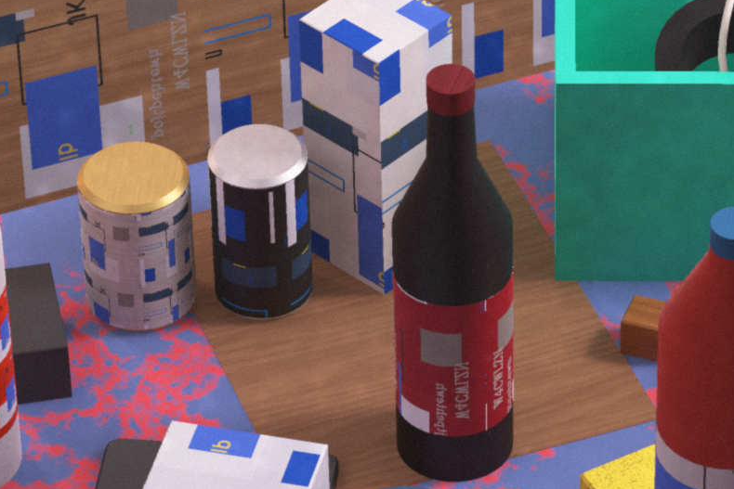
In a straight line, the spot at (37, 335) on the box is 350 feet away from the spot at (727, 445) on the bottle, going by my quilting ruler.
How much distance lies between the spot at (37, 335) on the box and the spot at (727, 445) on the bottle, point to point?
350 feet can't be right. It looks like about 1.7 feet.
